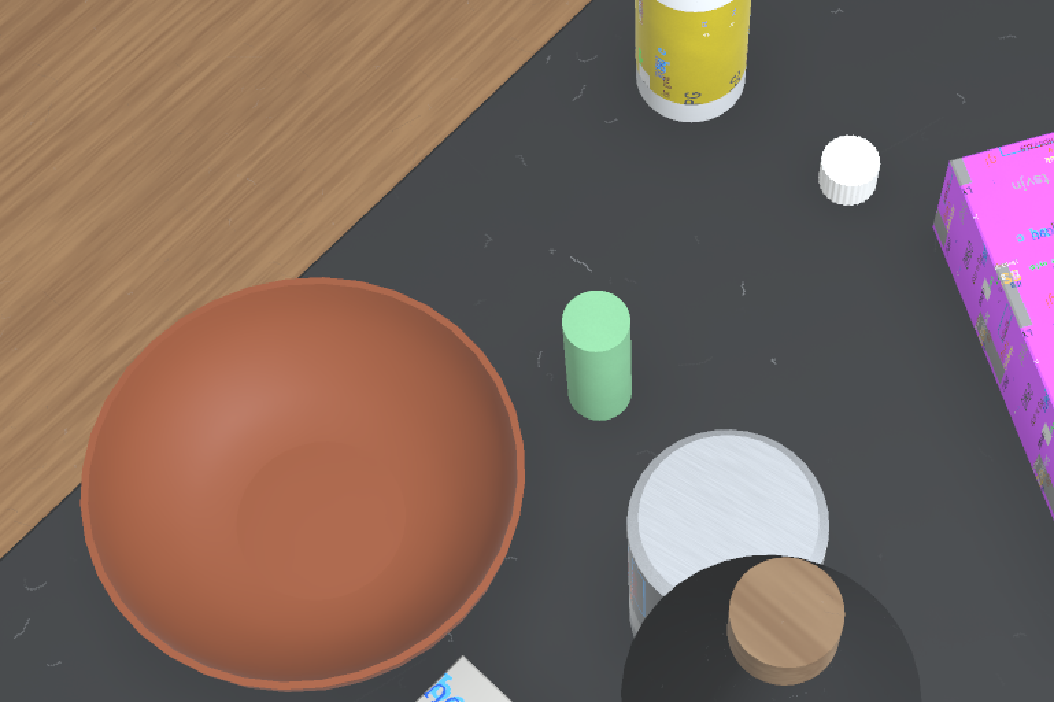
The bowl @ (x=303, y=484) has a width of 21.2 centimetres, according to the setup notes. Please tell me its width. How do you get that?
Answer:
True size: about 21.2 cm (as stated)
So the width is 21.2 cm.
